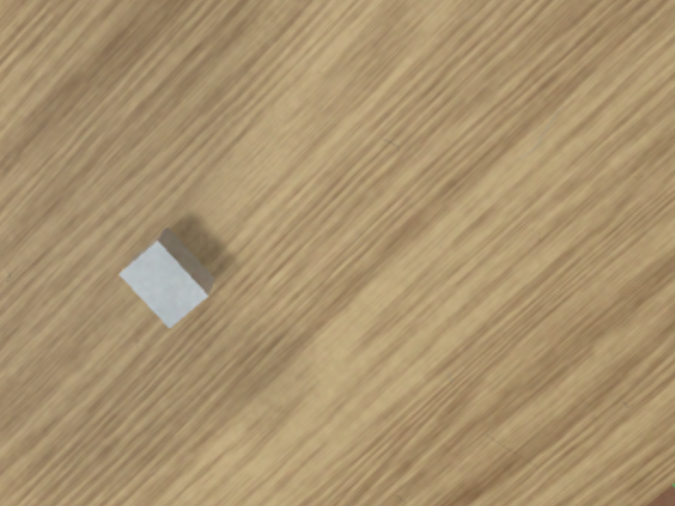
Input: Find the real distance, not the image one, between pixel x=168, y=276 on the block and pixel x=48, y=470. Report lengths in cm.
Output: Straight line: 12.6 cm.
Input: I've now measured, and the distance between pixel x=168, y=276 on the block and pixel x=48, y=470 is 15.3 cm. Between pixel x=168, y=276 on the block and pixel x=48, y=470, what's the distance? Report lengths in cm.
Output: 15.3 cm
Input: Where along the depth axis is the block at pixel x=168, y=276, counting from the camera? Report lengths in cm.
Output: That's 44.4 cm.
